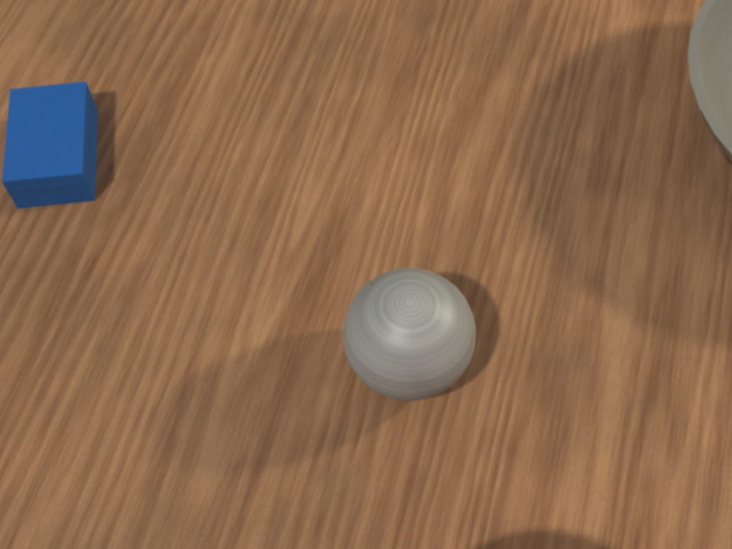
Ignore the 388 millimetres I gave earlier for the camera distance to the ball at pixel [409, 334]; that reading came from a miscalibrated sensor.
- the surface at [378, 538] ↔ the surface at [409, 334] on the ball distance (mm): 61
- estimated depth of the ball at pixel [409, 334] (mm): 285
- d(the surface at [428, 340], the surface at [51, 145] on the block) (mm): 154
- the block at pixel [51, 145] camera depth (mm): 349
